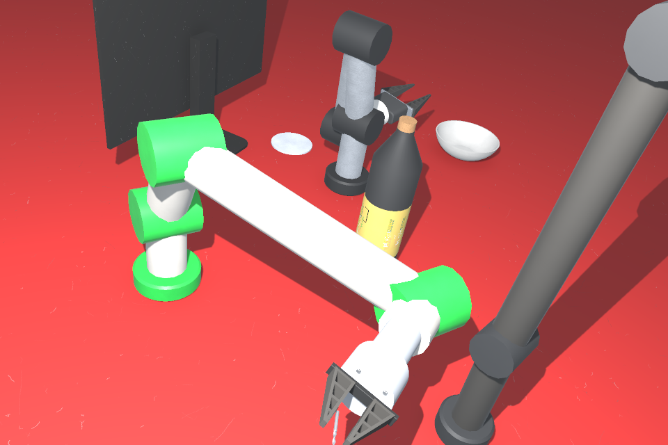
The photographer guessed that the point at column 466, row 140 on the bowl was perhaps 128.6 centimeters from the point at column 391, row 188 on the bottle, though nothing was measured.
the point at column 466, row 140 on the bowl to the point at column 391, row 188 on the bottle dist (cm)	68.2
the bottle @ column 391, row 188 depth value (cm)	98
